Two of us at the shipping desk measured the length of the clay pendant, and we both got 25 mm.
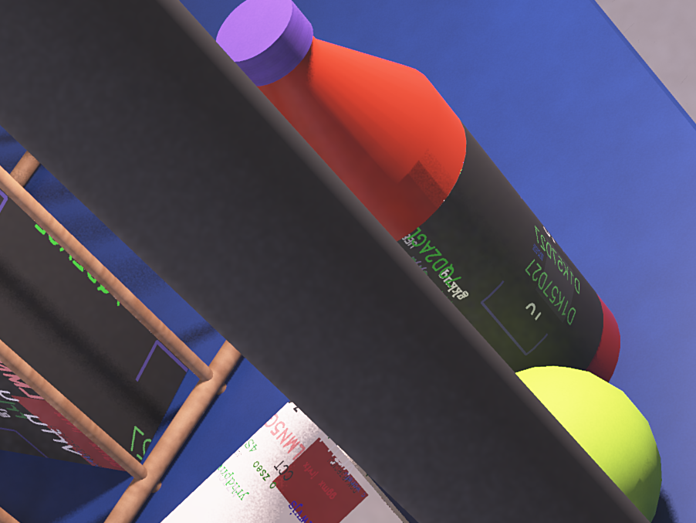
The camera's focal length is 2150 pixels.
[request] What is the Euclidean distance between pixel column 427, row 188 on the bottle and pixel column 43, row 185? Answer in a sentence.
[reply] The direct distance between pixel column 427, row 188 on the bottle and pixel column 43, row 185 works out to 407 mm.
